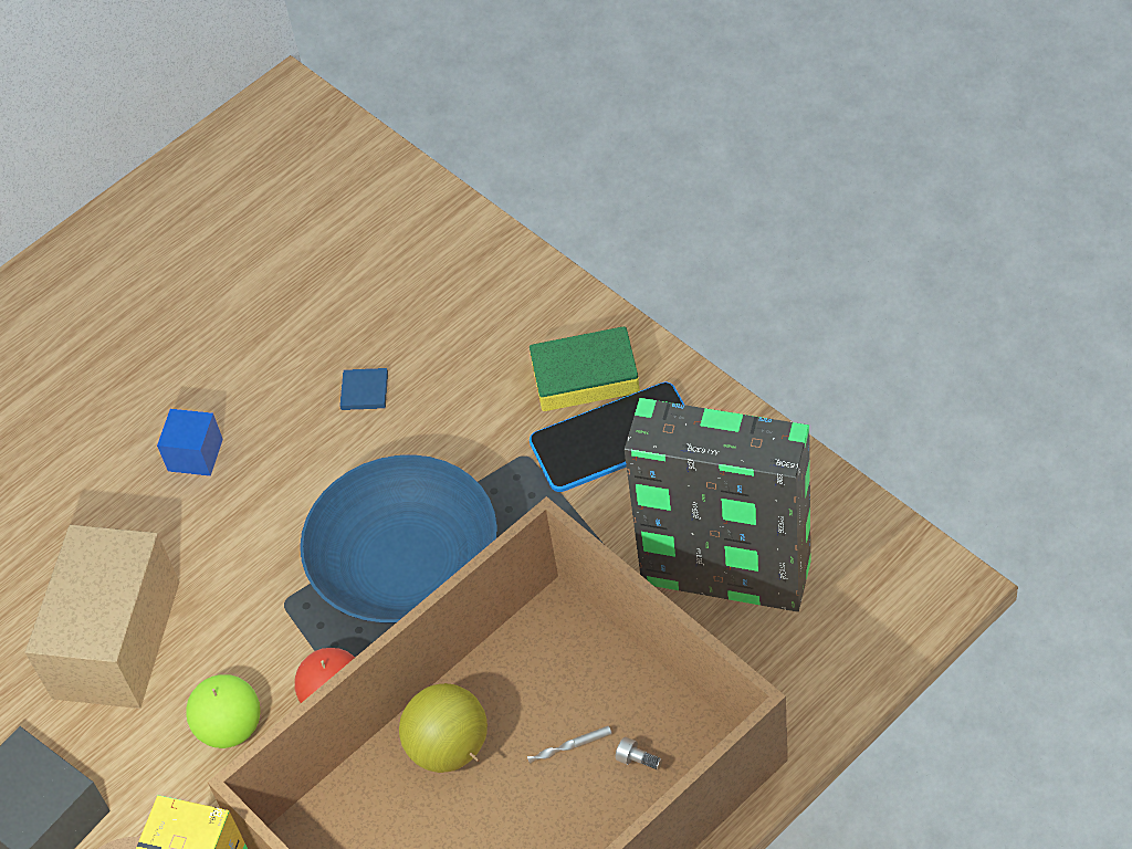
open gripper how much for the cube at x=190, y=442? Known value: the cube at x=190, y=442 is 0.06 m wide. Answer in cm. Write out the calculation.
Physical size = 6.0 cm (given)
No estimate is needed, so the answer is 6.0 cm.
